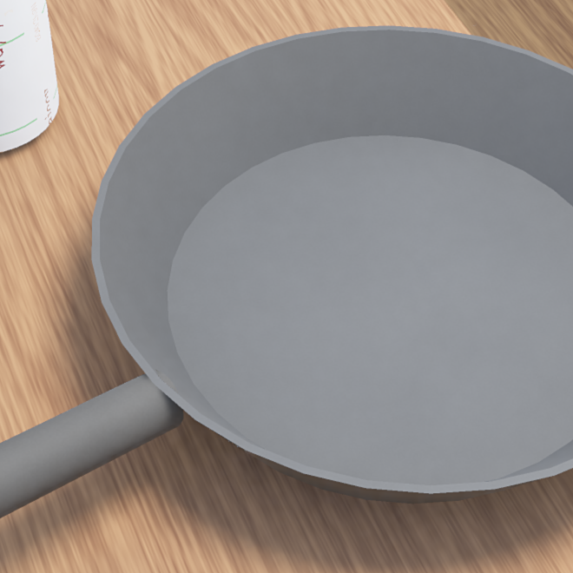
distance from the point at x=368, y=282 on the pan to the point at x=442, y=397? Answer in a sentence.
Measured point to point, the point at x=368, y=282 on the pan and the point at x=442, y=397 are 62 mm apart.
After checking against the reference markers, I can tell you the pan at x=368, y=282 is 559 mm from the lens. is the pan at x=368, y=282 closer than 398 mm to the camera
No.
